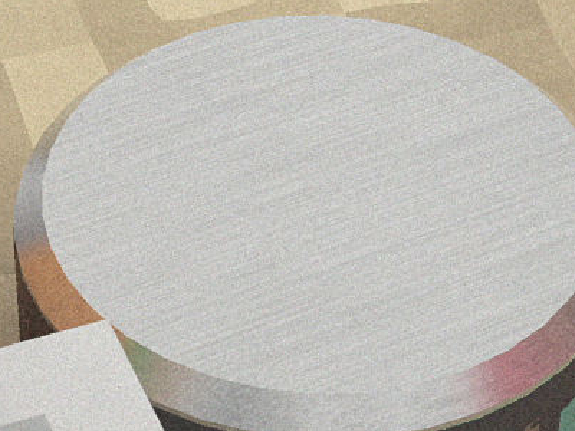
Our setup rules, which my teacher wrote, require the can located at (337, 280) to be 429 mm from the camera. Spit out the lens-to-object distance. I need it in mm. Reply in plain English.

Approximately 361 mm.

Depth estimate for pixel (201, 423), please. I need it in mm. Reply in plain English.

Roughly 348 mm from the viewpoint.

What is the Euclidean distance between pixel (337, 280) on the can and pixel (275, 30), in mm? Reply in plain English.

Estimated: 53 mm.

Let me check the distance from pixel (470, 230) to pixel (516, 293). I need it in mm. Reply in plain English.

roughly 13 mm

